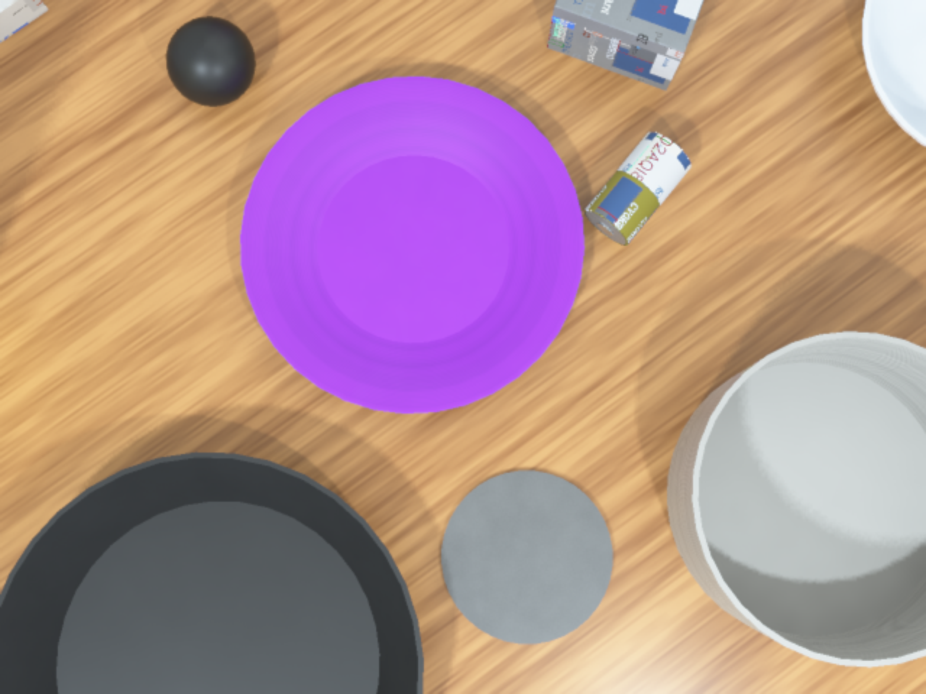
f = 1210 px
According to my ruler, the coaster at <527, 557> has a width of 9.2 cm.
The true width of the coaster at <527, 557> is 9.2 cm.
